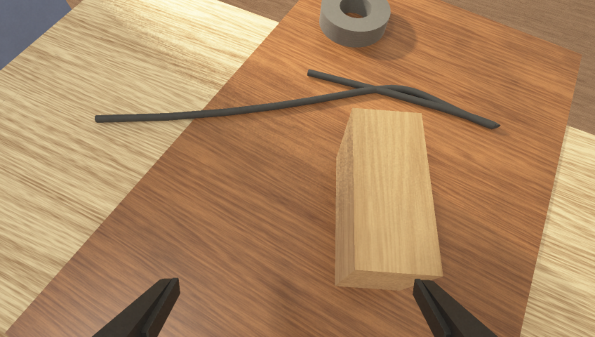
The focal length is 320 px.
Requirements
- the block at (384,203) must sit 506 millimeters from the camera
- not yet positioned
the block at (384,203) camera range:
175 millimeters
